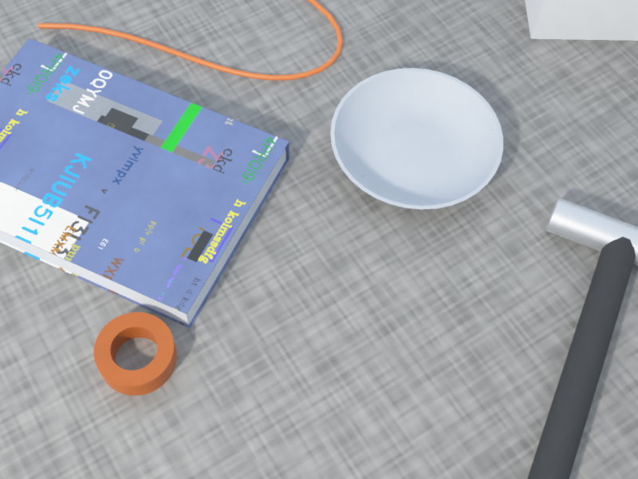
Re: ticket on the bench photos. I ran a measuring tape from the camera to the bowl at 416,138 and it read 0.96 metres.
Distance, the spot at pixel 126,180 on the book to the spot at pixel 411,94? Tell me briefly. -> It comes to 0.33 metres.
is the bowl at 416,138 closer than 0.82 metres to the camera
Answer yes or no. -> no
